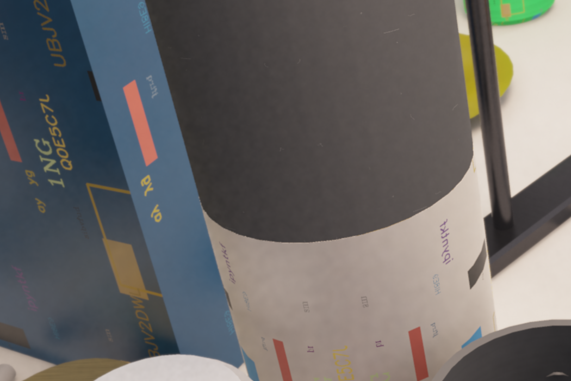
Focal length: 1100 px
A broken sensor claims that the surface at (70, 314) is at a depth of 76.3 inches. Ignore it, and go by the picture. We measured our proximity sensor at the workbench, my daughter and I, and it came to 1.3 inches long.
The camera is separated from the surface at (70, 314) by 20.3 inches.
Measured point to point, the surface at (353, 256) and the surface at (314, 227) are 0.6 inches apart.
